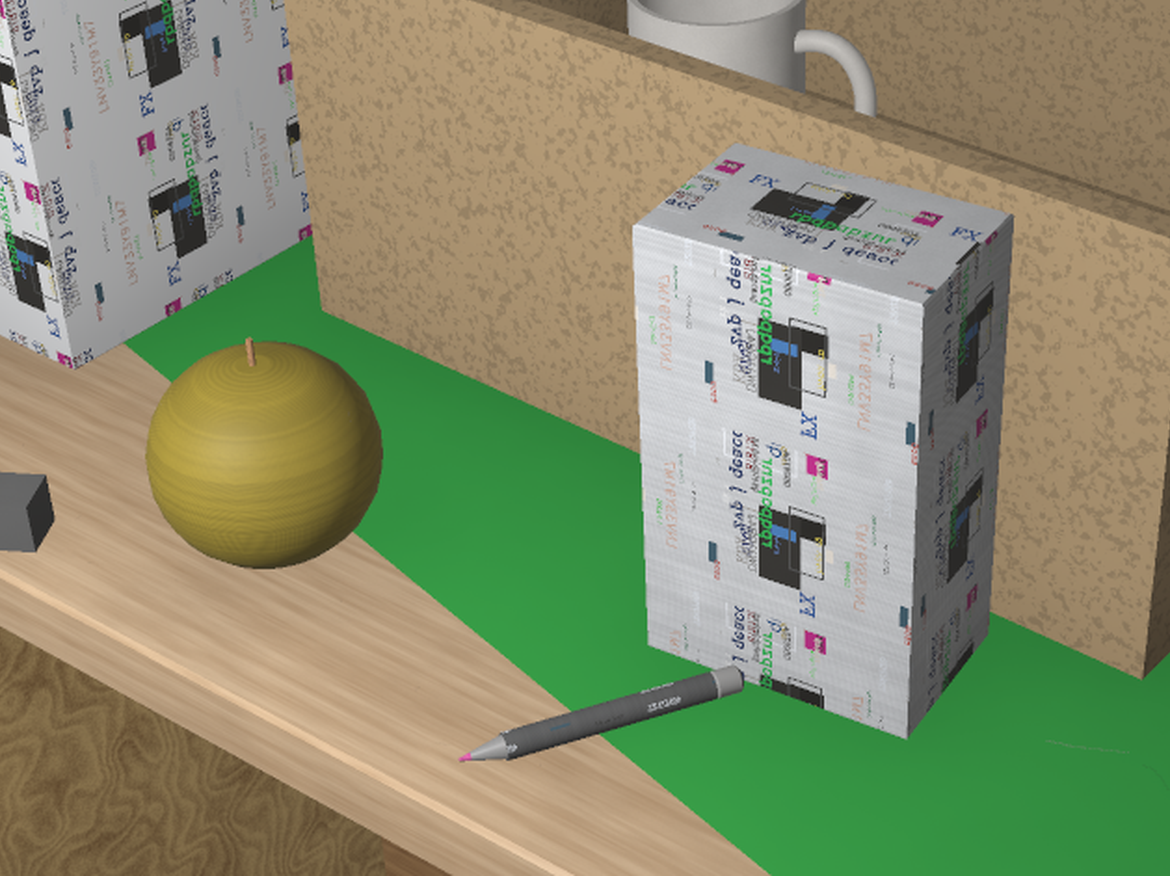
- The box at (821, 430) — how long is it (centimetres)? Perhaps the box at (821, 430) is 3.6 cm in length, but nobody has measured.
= 18
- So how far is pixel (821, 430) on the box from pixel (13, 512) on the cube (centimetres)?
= 31.9
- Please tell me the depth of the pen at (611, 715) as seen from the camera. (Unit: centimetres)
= 80.5
